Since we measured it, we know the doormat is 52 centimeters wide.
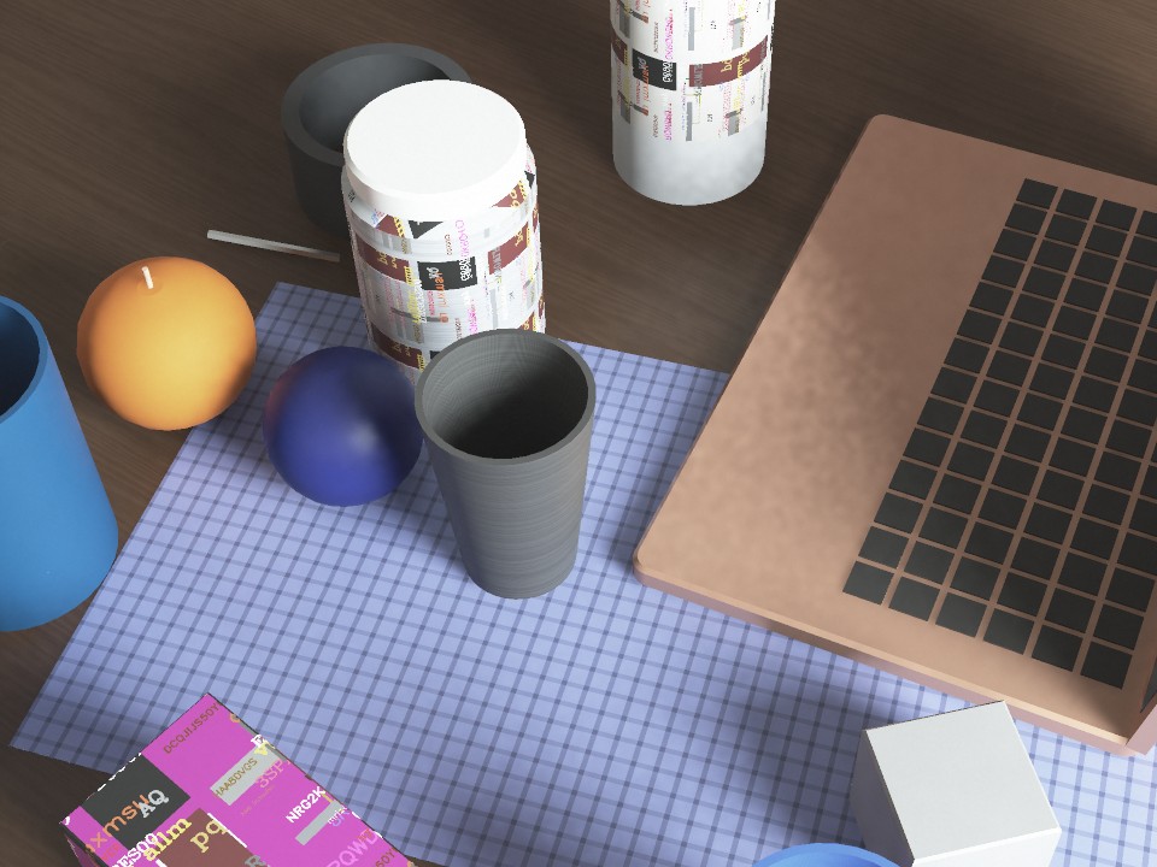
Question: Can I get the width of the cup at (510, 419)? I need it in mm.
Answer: approx. 61mm

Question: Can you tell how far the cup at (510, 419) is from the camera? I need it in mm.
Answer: approx. 704mm

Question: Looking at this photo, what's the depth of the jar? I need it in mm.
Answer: approx. 702mm

